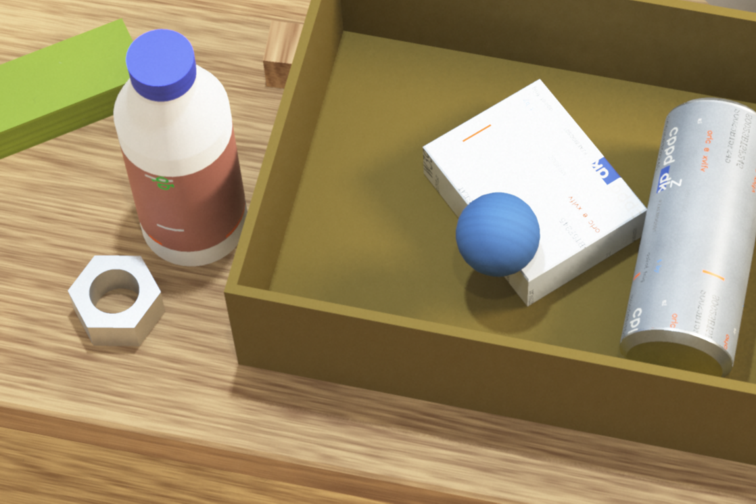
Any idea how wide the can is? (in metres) 0.052
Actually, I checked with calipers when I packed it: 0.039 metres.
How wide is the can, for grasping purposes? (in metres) 0.039
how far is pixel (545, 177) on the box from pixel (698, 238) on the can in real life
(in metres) 0.067
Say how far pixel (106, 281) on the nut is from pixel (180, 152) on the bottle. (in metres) 0.079
